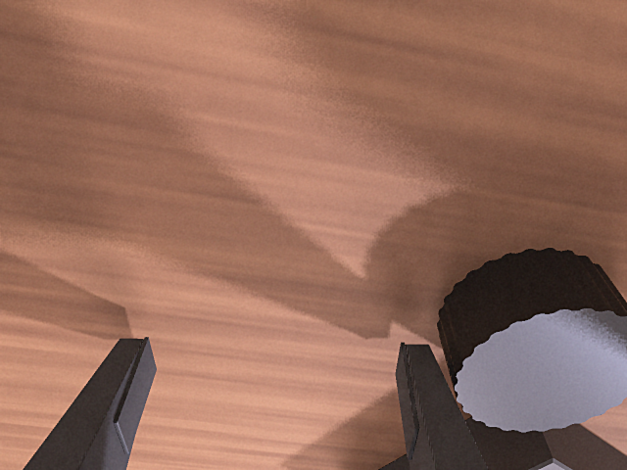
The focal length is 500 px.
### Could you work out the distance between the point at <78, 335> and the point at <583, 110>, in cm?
14

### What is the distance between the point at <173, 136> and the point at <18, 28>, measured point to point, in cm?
3.4

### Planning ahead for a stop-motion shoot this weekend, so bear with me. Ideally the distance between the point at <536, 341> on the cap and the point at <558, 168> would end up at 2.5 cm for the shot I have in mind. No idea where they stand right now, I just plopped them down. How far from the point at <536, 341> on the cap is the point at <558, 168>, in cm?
3.9

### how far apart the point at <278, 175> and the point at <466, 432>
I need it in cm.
6.9

